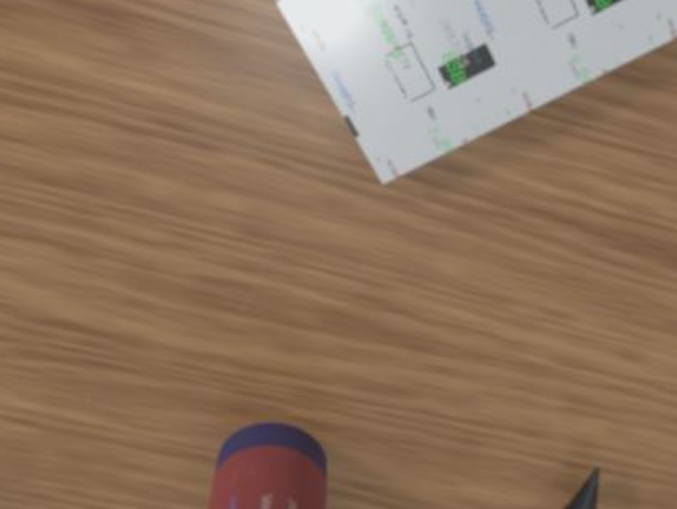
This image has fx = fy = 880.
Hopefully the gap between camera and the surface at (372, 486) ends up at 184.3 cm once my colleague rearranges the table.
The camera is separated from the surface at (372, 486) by 40.1 cm.
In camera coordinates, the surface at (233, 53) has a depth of 30.3 cm.
